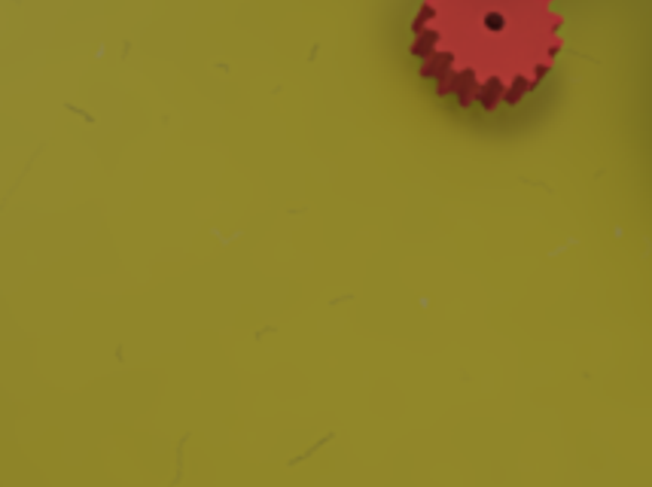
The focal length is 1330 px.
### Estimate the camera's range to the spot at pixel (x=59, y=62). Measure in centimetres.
33

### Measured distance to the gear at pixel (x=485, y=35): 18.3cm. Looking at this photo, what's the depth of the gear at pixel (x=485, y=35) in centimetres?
18.3

